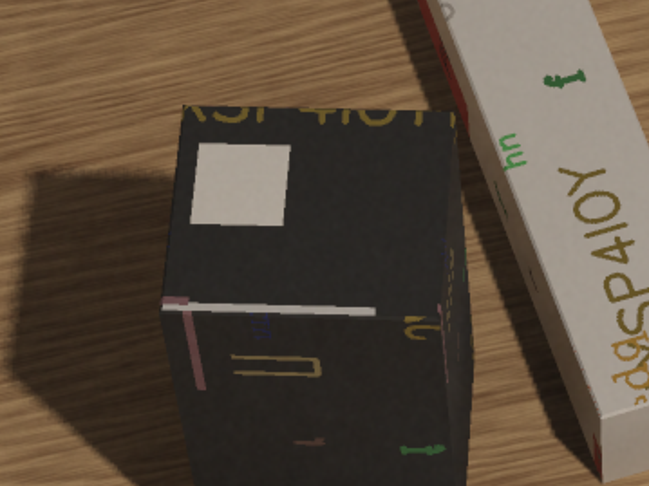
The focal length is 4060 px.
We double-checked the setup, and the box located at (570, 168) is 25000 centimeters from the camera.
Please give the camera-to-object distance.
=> It looks closer to 116.7 centimeters, so I'd double-check that 25000 centimeters.
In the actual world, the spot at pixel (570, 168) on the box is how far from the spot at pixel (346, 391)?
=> 13.1 centimeters
